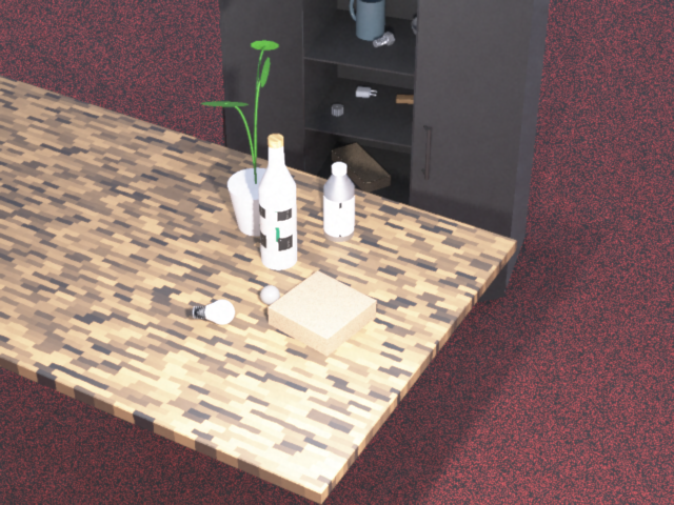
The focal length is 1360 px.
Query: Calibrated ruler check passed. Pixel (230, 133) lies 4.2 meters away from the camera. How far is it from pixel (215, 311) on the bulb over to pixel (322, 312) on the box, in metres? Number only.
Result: 0.25
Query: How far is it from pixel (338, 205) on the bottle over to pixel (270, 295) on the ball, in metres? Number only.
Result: 0.32
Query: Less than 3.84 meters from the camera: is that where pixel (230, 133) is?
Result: Nope
